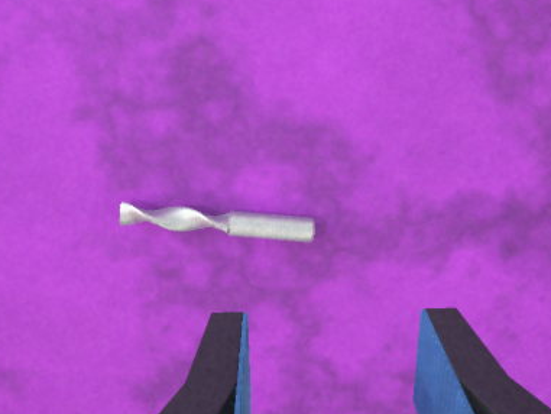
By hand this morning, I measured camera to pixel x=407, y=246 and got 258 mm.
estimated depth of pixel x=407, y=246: 258 mm
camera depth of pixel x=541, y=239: 259 mm
